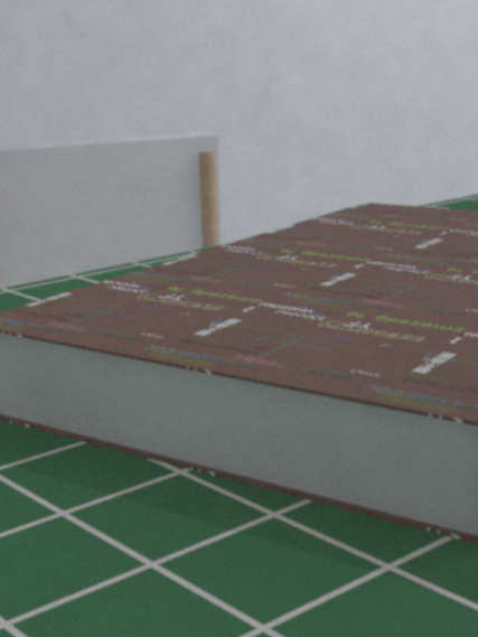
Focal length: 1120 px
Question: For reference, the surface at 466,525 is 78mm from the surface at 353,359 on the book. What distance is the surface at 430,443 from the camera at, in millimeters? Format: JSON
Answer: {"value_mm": 356}

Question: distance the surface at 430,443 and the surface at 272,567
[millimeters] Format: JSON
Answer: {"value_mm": 64}

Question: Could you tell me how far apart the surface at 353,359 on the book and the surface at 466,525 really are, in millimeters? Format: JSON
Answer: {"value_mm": 78}

